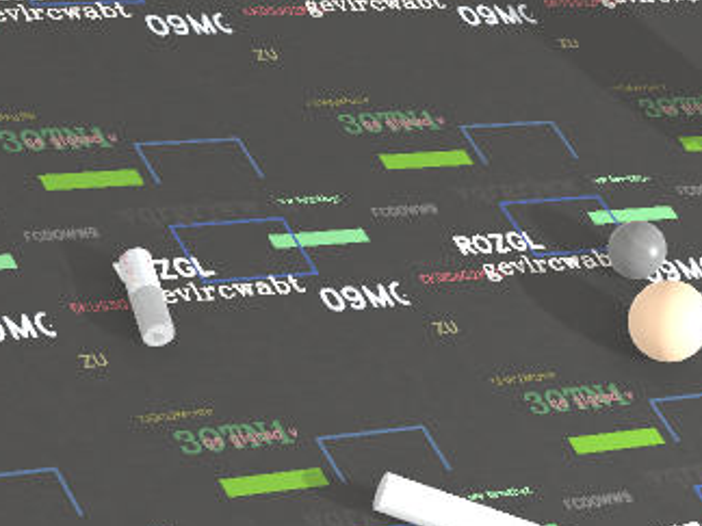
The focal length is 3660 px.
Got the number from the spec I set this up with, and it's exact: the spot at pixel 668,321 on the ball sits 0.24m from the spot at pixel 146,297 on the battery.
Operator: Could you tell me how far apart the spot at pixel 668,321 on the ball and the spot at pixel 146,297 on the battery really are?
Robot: 0.24m
